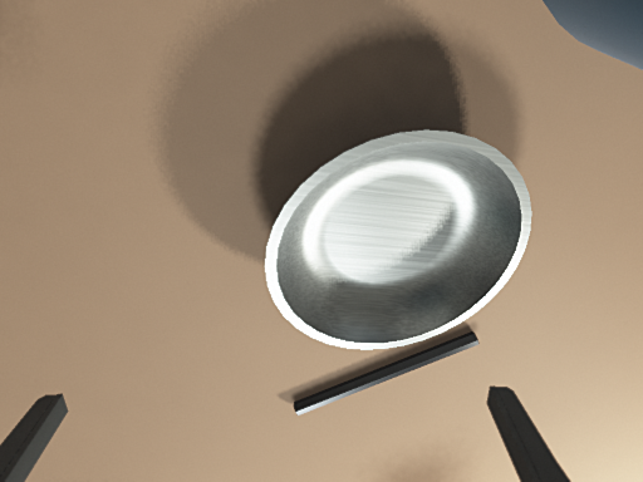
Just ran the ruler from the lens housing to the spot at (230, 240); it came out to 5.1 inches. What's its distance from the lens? 5.1 inches.
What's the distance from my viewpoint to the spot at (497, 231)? 5.2 inches.
